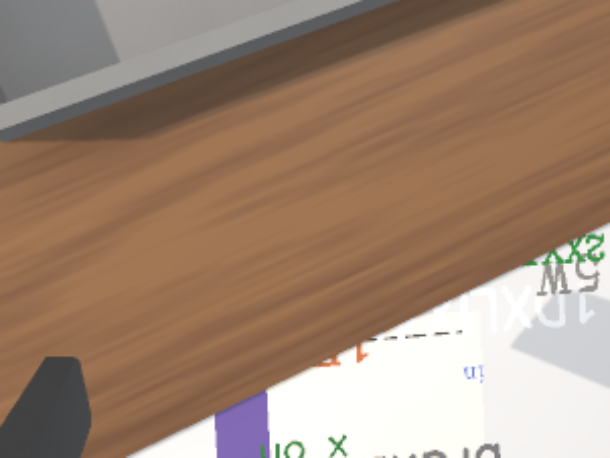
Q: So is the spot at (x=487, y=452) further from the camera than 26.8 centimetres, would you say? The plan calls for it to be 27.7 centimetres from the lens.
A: No
